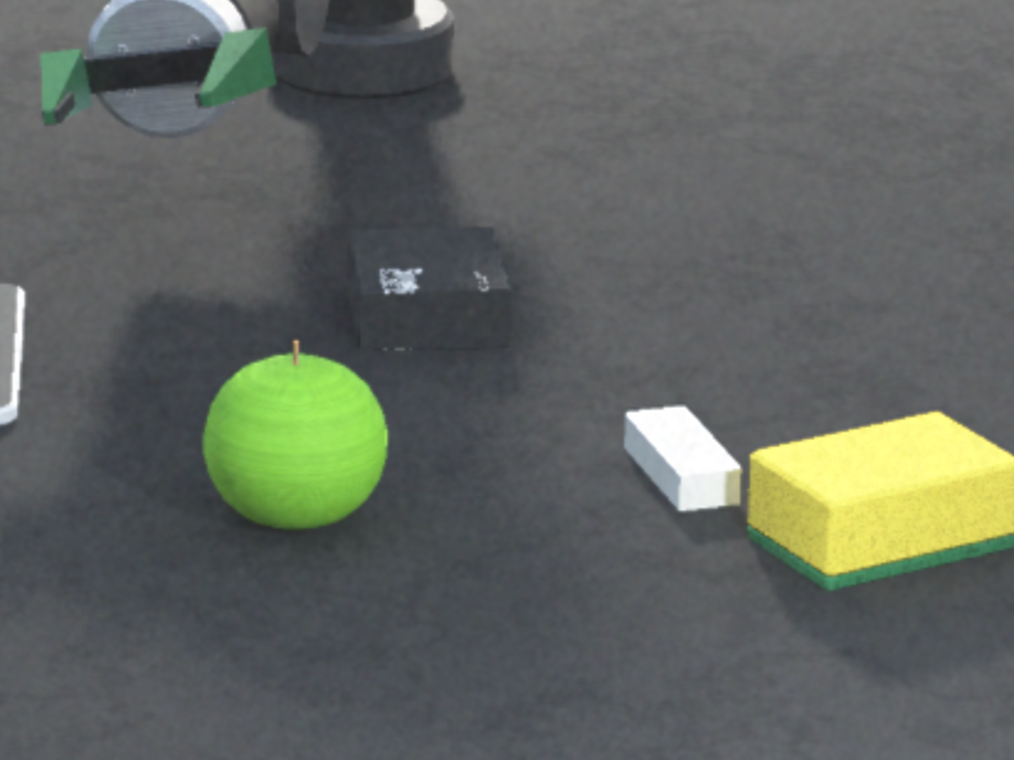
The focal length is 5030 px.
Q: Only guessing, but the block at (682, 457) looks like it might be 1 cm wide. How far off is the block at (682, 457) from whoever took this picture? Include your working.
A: Actual size ≈ 3.3 cm
Edges: (654, 482), (708, 435)
Size in the image = √((708 - 654)² + (482 - 435)²) = 72 px
Depth = focal length × actual size / size in the image = 5030 × 3.3 / 72 = 230.5 cm
